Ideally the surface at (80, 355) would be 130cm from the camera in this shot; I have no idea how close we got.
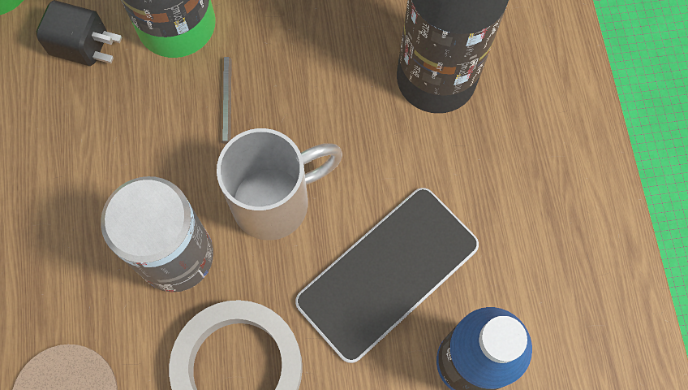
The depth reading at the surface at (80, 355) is 67.7cm.
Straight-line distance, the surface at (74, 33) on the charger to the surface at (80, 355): 28.3cm.
